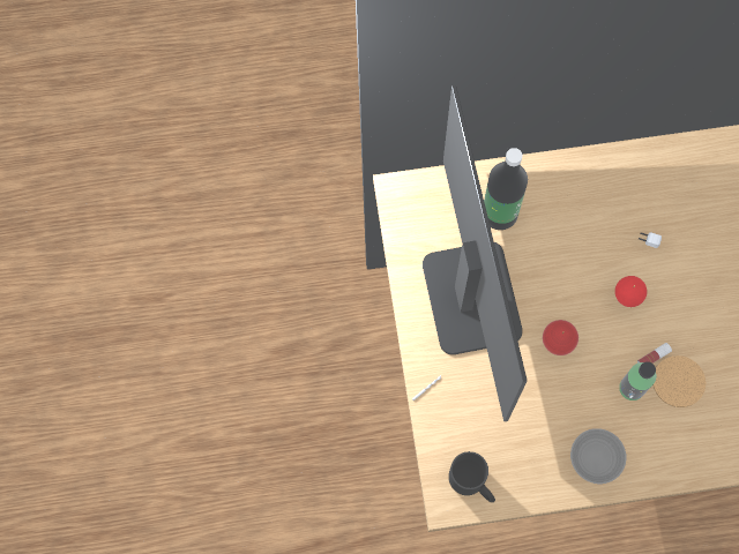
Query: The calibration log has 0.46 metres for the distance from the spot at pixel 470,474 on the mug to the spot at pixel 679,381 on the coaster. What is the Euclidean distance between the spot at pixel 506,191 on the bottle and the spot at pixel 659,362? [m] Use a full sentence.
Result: The straight-line distance between the spot at pixel 506,191 on the bottle and the spot at pixel 659,362 is 0.47 metres.
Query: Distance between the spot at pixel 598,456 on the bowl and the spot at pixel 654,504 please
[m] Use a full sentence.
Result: The direct distance between the spot at pixel 598,456 on the bowl and the spot at pixel 654,504 works out to 0.99 metres.
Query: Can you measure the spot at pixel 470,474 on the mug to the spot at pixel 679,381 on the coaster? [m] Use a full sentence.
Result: A string stretched from the spot at pixel 470,474 on the mug to the spot at pixel 679,381 on the coaster would measure 0.46 metres.
